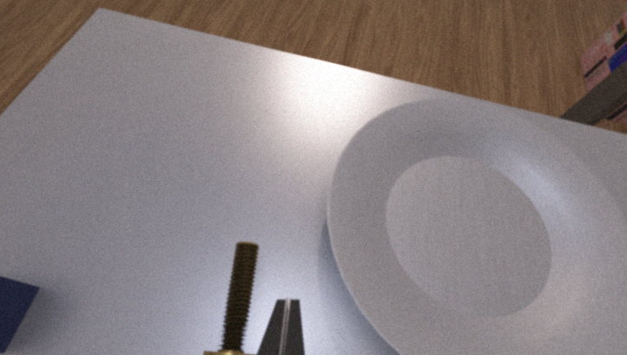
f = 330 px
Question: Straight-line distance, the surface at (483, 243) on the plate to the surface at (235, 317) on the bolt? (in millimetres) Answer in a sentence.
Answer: I'd say 182 millimeters.

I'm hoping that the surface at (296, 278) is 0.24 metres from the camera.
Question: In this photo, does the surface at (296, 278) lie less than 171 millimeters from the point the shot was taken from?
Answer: No.

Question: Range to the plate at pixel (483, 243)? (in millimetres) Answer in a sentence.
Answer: The camera is 250 millimeters from the plate at pixel (483, 243).

